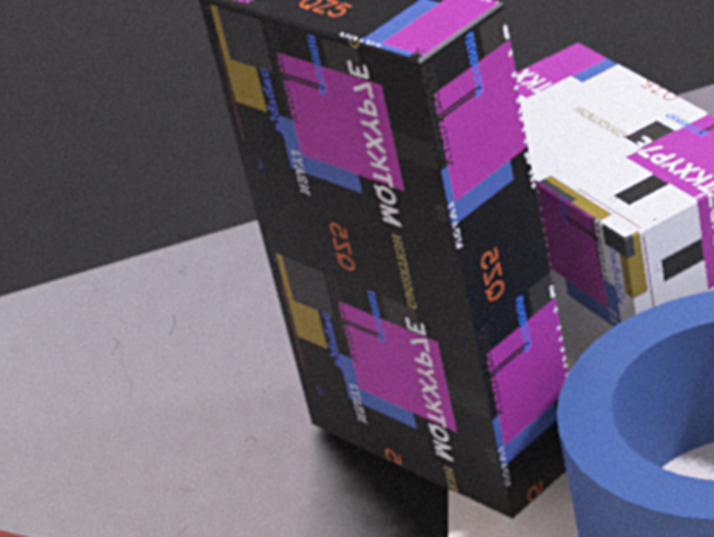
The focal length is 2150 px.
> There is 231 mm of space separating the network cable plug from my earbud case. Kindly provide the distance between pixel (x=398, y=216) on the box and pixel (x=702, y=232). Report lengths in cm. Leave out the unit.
11.1
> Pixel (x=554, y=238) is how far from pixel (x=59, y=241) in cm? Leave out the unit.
173.1
